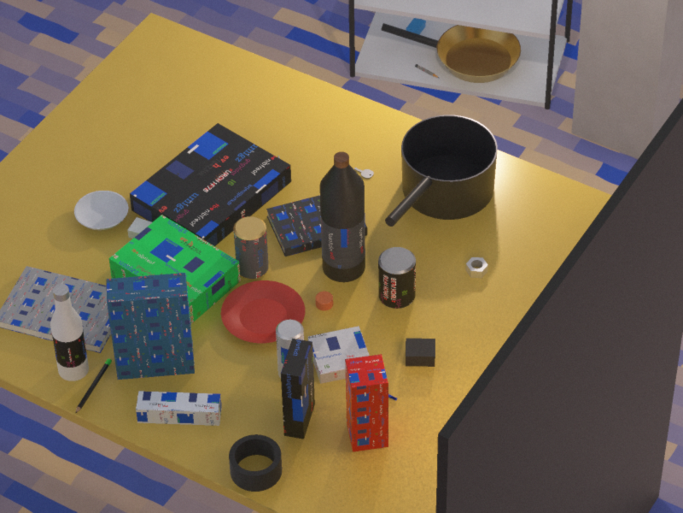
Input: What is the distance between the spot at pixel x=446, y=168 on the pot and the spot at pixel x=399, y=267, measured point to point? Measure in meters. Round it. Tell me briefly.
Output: My estimate is 0.4 metres.
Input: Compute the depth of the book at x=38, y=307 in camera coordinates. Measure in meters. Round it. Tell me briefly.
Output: The depth is 4.4 metres.
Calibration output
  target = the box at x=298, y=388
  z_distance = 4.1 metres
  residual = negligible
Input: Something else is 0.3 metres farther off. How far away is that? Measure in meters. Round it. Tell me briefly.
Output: Going by the figure you gave, it's 4.4 metres.
